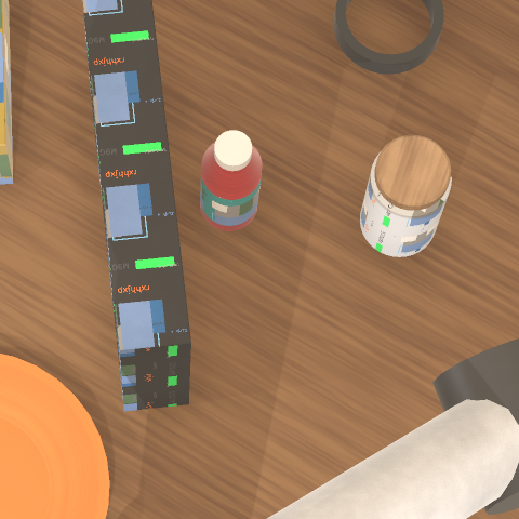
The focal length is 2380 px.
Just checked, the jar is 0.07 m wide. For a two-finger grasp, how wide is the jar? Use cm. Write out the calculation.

Actual size ≈ 7.0 cm (as stated)
So the width is 7.0 cm.
